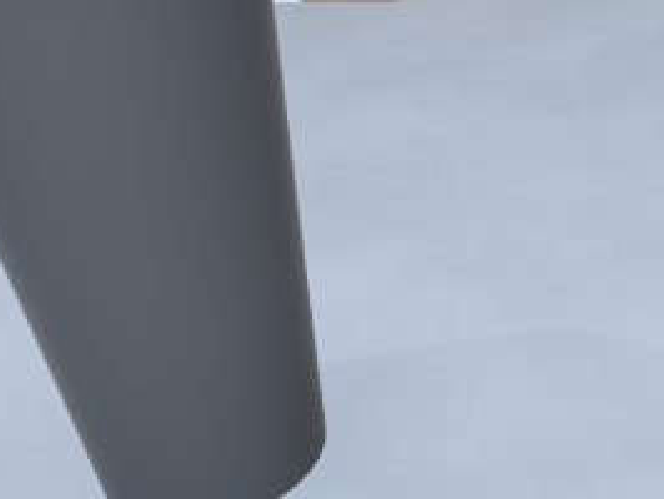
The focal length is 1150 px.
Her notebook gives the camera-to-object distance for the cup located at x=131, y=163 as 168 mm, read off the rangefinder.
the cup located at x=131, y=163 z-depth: 168 mm
